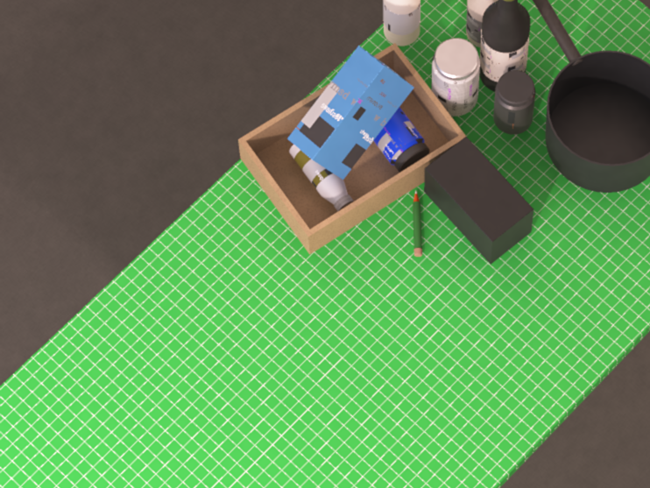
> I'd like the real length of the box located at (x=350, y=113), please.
0.6 feet
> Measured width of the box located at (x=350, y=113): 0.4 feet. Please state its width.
0.4 feet
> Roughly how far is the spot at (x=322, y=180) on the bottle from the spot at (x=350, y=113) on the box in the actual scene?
0.5 feet
